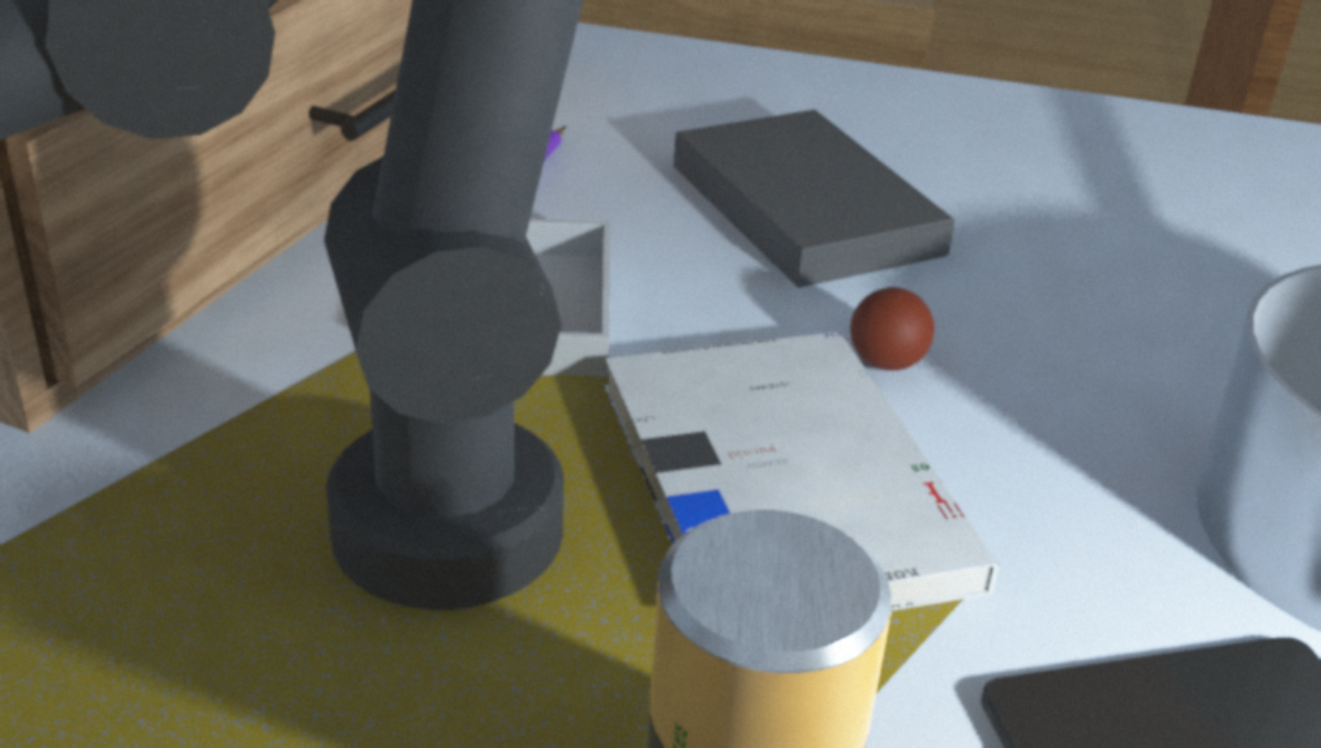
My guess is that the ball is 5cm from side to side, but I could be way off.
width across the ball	4cm
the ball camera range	74cm
